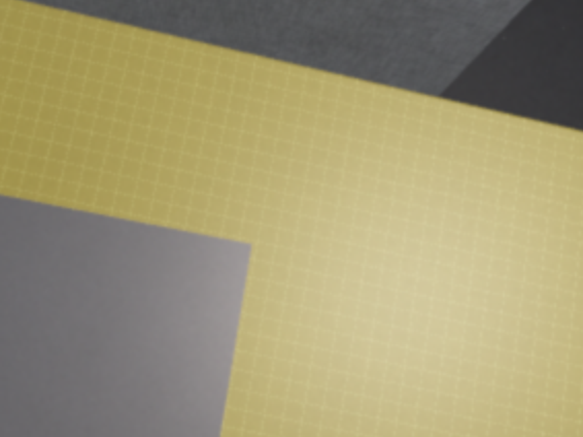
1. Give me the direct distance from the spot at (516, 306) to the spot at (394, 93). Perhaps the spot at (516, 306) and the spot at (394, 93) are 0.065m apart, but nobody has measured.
The segment joining the spot at (516, 306) and the spot at (394, 93) has a length of 0.127m.
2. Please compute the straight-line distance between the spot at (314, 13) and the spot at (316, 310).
The segment joining the spot at (314, 13) and the spot at (316, 310) has a length of 0.518m.
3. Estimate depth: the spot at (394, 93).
The depth of the spot at (394, 93) is 0.465m.
